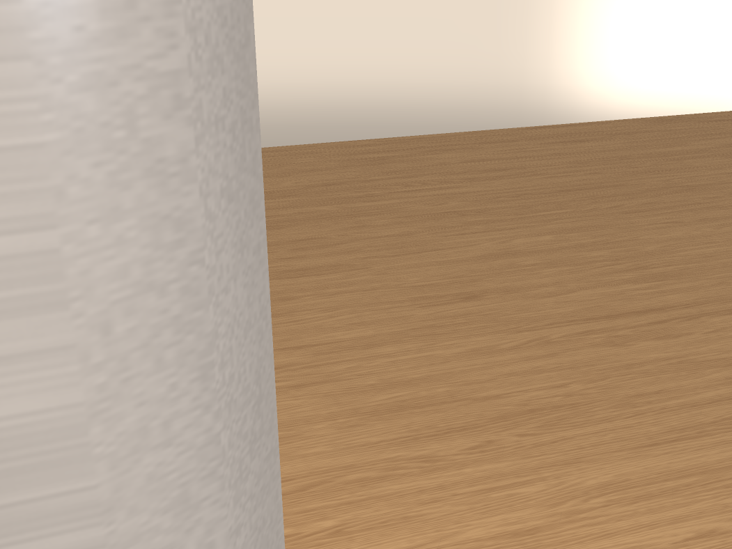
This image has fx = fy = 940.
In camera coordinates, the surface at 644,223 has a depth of 3.647m.
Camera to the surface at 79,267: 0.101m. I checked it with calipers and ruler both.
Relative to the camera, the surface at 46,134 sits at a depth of 0.094m.
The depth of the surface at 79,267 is 0.101m.
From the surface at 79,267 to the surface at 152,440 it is 0.026m.
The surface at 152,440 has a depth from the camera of 0.115m.
